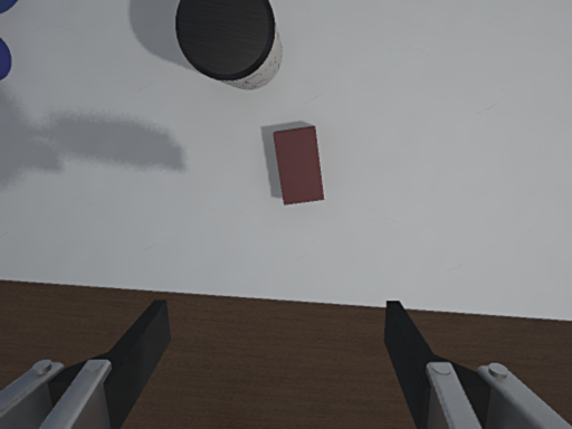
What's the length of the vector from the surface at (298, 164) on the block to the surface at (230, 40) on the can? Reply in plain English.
The straight-line distance between the surface at (298, 164) on the block and the surface at (230, 40) on the can is 14 centimeters.
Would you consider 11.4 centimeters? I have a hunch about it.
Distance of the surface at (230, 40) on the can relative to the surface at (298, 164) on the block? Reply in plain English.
A straight line from the surface at (298, 164) on the block to the surface at (230, 40) on the can would be 14 centimeters long.
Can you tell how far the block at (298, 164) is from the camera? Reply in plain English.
The distance between the lens and the block at (298, 164) is 35.7 centimeters.
